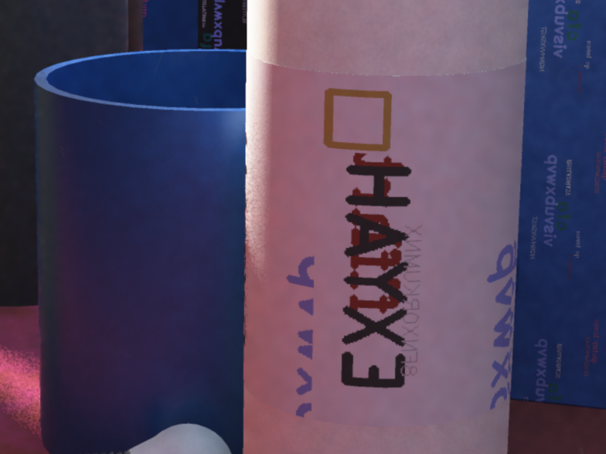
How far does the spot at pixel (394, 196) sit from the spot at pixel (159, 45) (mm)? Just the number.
476
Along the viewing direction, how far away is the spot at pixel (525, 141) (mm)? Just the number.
536
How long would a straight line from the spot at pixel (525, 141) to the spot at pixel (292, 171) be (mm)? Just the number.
142
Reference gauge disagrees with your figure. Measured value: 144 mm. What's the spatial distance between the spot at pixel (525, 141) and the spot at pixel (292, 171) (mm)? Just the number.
144
